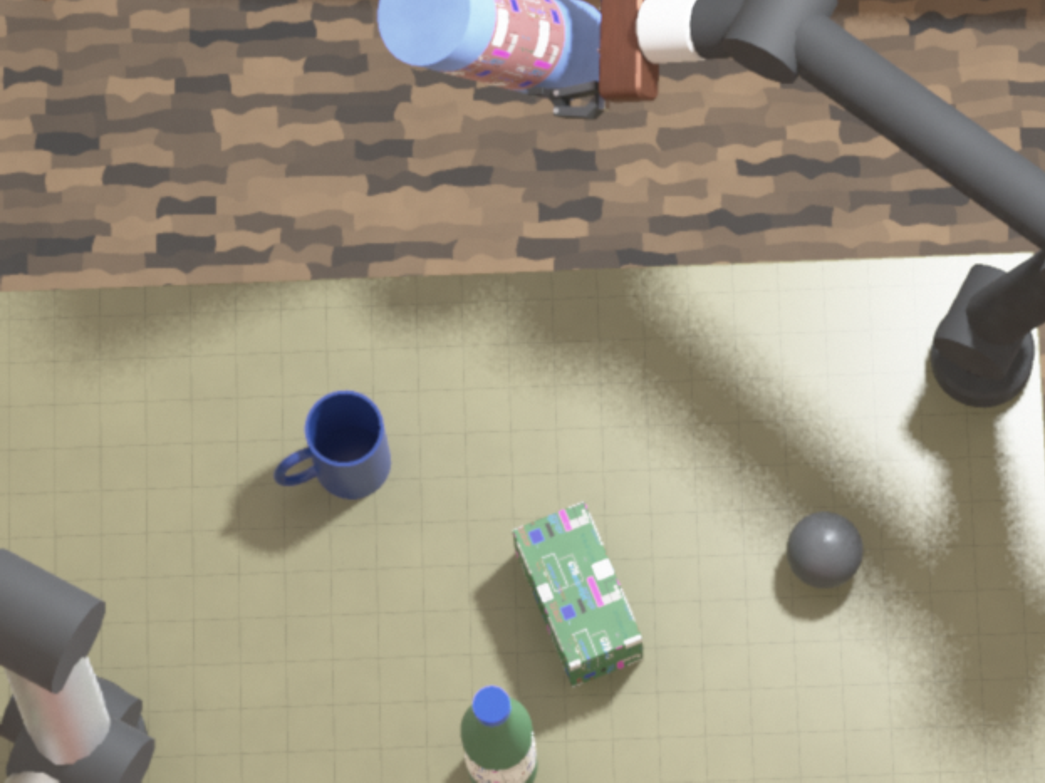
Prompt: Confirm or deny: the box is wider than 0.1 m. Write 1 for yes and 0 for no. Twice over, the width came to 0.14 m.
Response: 1

